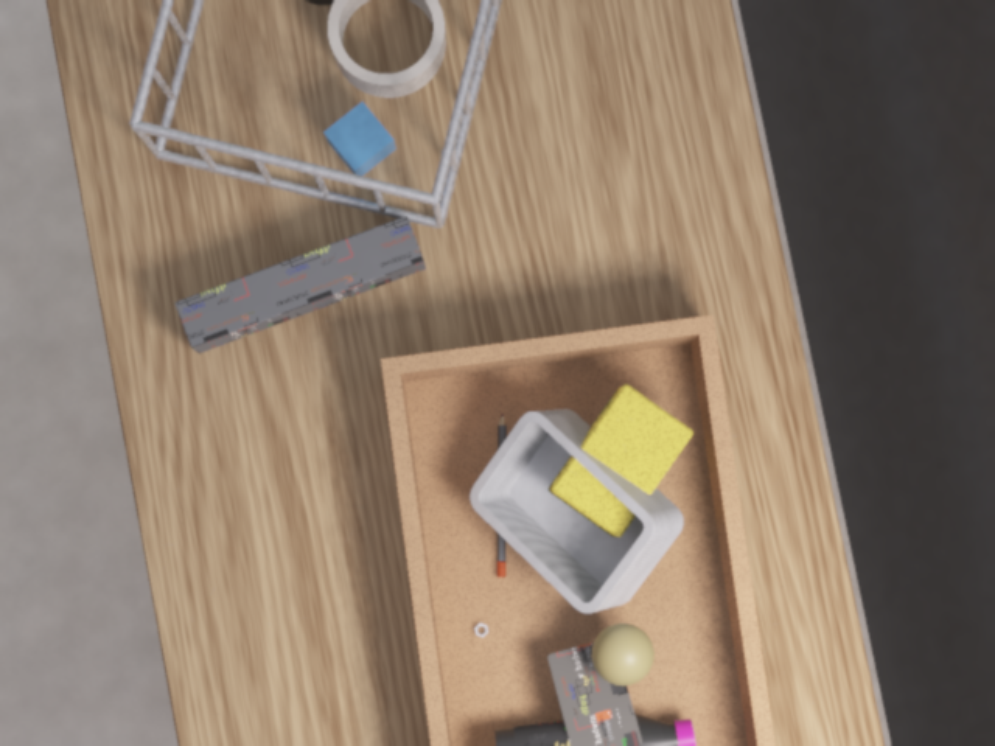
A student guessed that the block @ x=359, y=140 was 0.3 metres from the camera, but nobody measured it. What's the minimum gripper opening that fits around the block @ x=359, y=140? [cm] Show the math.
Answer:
Depth ~ 175.5 cm
Endpoints: (339, 156), (379, 124)
Size in pixels = sqrt((379 - 339)**2 + (156 - 124)**2) = 51 px
Focal length ~ 2200 px
True size = depth * size in pixels / focal length = 175.5 * 51 / 2200 = 4.1 cm
